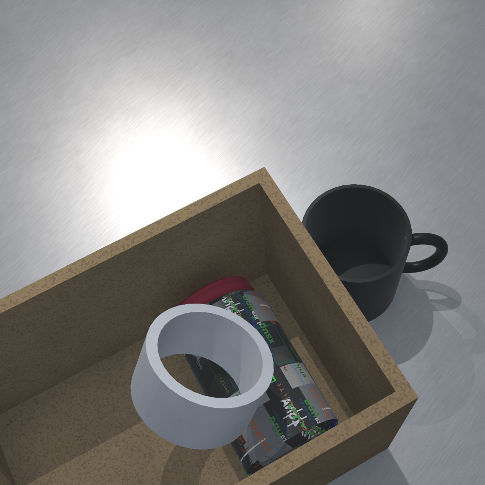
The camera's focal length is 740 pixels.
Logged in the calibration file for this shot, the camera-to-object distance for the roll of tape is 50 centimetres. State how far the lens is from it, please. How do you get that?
Distance = 50.0 cm, as given
No estimate is needed, so the answer is 50.0 cm.
